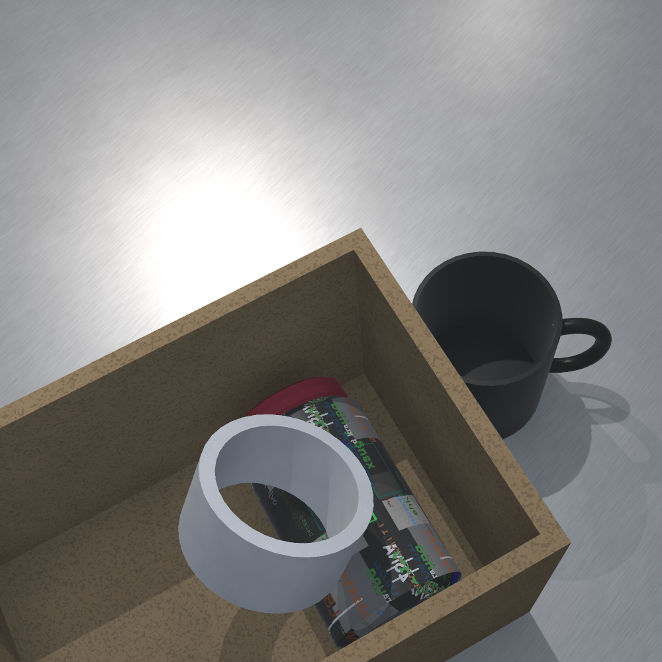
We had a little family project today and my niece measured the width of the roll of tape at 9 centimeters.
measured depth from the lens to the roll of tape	49 centimeters
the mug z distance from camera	72 centimeters
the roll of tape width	9 centimeters
